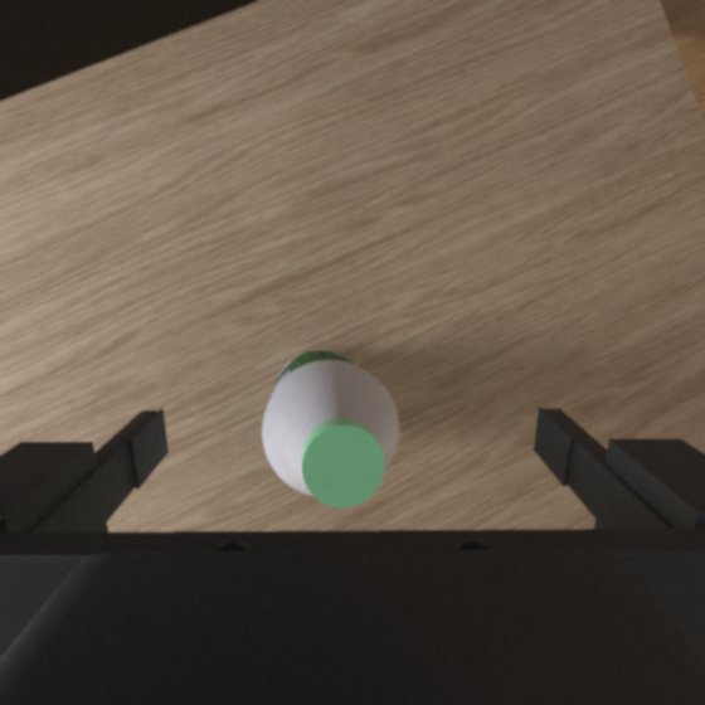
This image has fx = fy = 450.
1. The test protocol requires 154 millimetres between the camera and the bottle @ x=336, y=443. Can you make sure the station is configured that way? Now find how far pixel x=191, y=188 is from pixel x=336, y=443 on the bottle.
About 250 millimetres
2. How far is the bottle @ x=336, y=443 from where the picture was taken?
About 161 millimetres
